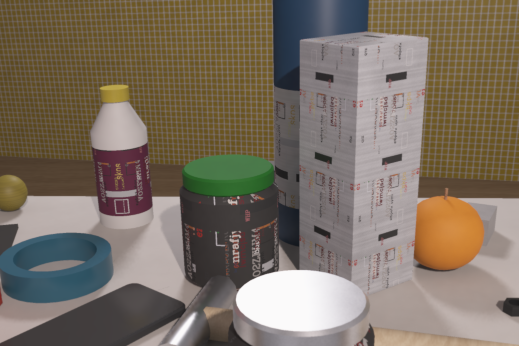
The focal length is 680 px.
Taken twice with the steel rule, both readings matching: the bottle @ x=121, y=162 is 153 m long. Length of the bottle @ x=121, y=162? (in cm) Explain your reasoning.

153 m can't be right, so I'll go by the picture.
Distance from the camera ≈ 72.6 cm
Endpoints: (114, 85), (127, 228)
Apparent size = sqrt((127 - 114)^2 + (228 - 85)^2) = 144 px
True size = distance from the camera * apparent size / focal length = 72.6 * 144 / 680 = 15.4 cm
